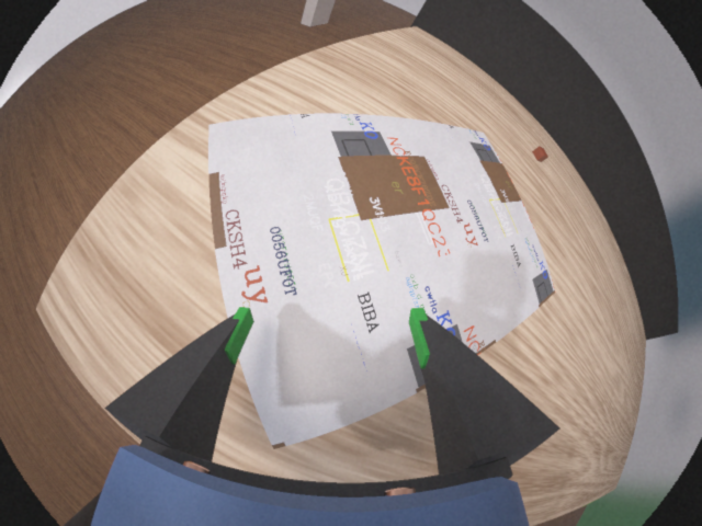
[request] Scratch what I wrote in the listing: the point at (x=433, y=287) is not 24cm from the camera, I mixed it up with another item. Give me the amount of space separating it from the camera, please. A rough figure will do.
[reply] Around 15cm
